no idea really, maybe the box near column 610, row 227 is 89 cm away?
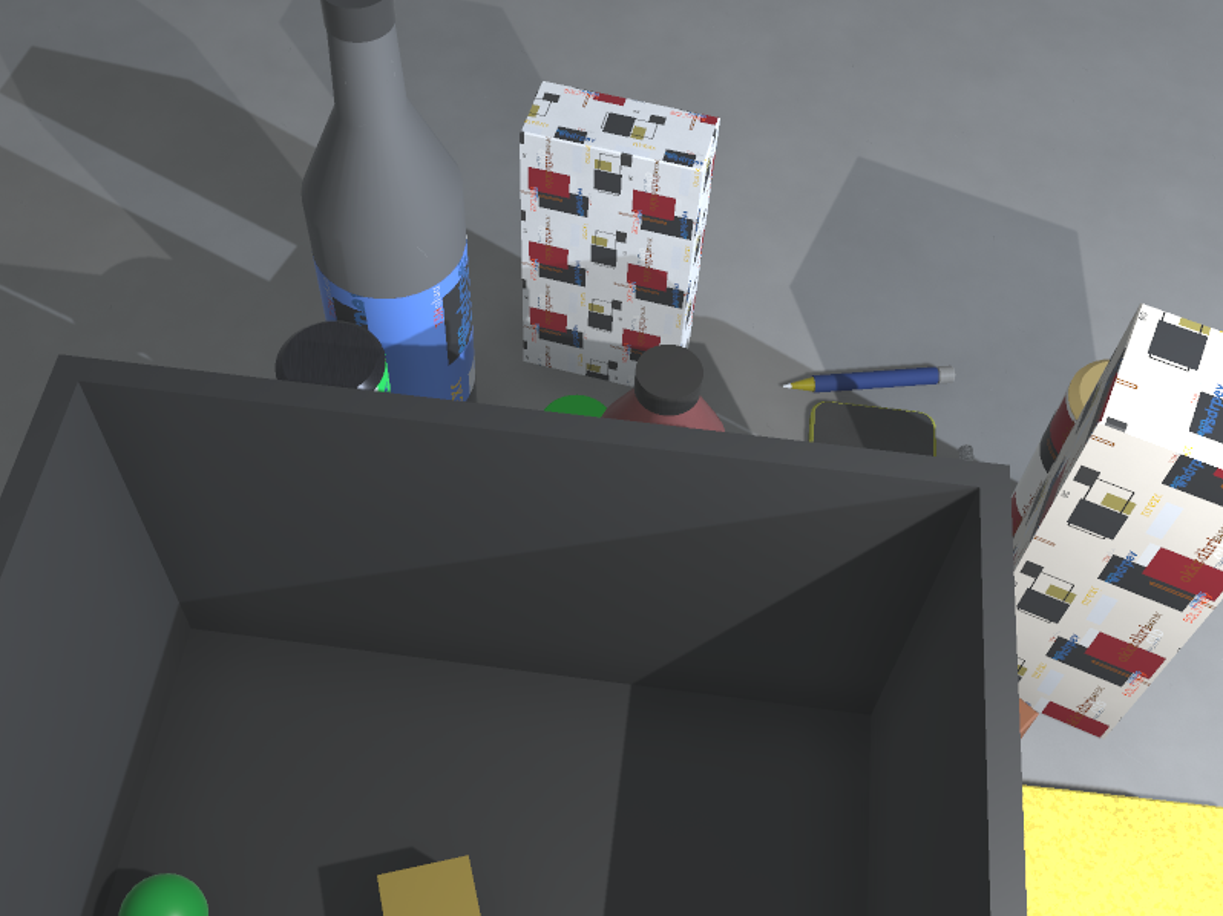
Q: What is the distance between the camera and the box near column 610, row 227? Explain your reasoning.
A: Actual span ≈ 9.6 cm
Opposite edges: (521, 224), (700, 249)
Span in pixels = √((700 - 521)² + (249 - 224)²) = 181 px
Focal length ≈ 1440 px
Depth = focal length · actual span / span in pixels = 1440 · 9.6 / 181 = 76.4 cm
